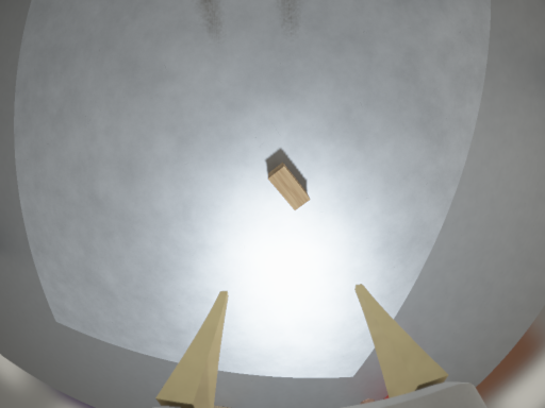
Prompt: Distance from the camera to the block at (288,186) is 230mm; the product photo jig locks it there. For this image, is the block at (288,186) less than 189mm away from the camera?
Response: No.

